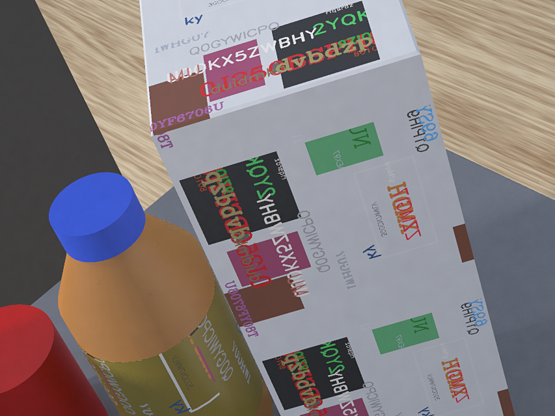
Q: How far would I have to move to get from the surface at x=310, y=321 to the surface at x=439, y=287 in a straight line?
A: 40 mm
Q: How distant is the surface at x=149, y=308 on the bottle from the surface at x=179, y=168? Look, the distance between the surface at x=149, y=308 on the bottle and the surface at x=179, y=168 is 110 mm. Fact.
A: 110 mm
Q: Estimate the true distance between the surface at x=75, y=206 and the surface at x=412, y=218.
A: 128 mm
